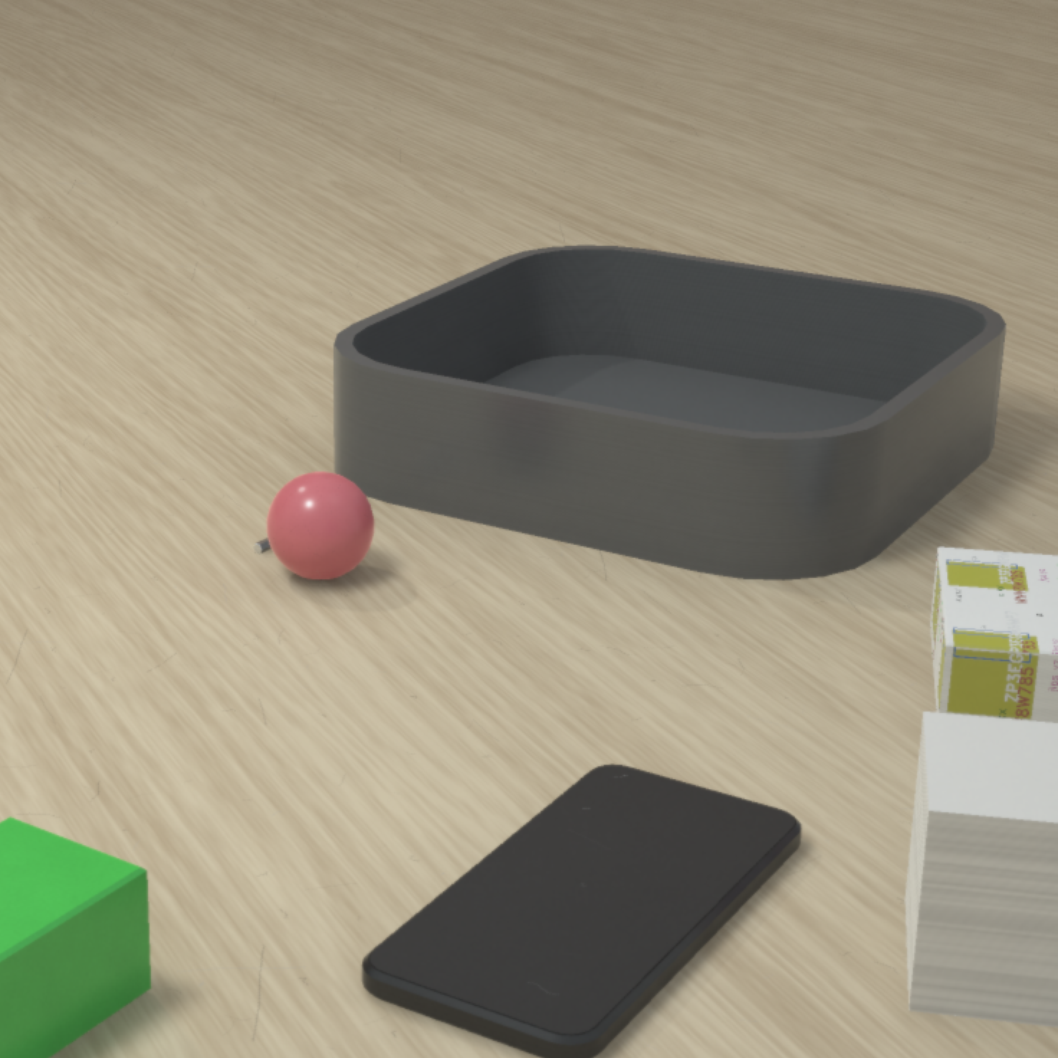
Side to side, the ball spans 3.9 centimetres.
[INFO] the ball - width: 3.9 centimetres
